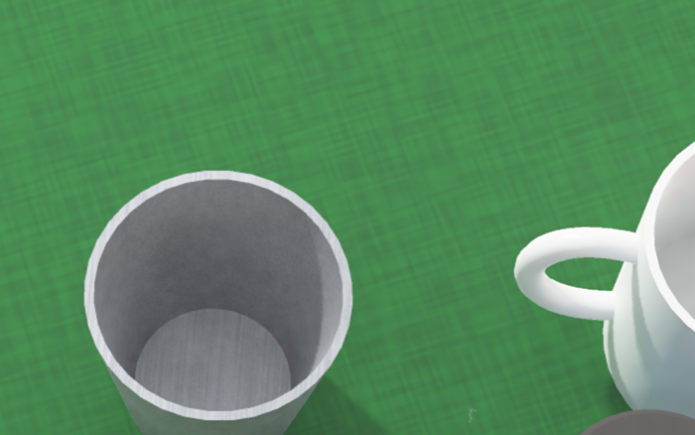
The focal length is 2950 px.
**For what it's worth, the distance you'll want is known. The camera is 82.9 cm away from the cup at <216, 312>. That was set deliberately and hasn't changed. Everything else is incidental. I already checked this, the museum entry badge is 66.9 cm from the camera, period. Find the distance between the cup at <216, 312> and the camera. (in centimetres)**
82.9

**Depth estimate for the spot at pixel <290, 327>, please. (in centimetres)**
81.4

